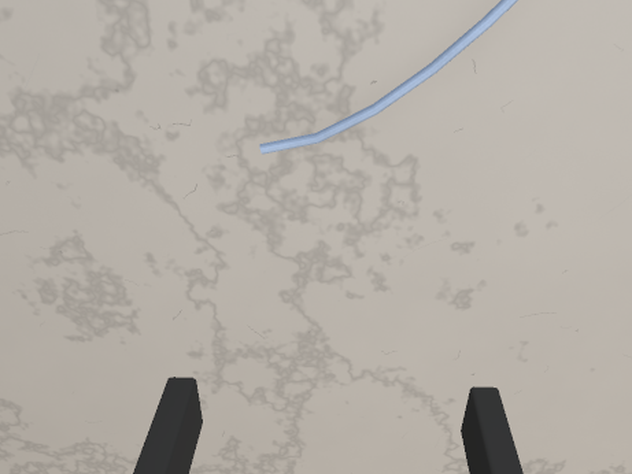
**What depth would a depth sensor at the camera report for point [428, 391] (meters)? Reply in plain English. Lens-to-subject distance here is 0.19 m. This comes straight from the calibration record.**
That's 0.19 m.

